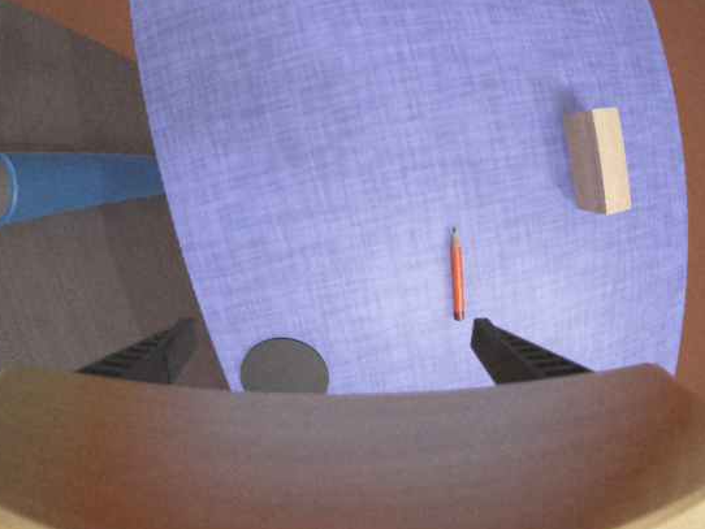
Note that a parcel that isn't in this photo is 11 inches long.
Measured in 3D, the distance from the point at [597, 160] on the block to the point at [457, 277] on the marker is 7 inches.
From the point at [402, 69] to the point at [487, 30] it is 4 inches.
